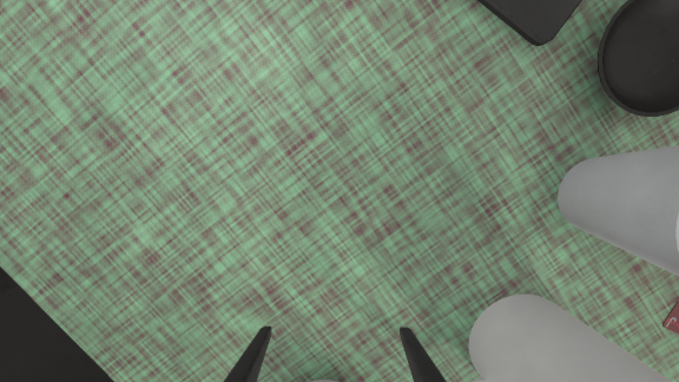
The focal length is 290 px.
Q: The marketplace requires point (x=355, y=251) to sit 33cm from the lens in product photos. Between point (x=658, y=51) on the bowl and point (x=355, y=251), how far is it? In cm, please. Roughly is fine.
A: 28
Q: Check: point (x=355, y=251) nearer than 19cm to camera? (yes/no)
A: No
